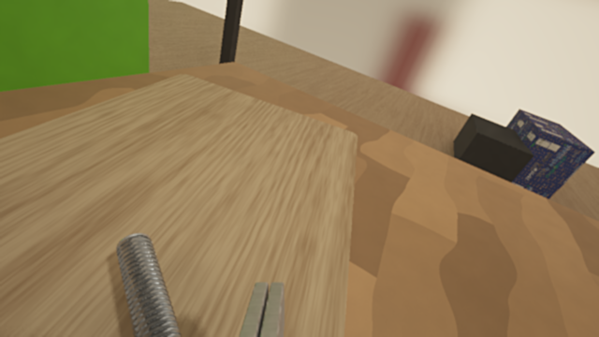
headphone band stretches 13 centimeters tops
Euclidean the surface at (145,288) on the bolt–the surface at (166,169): 12 centimeters
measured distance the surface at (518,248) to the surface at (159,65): 263 centimeters
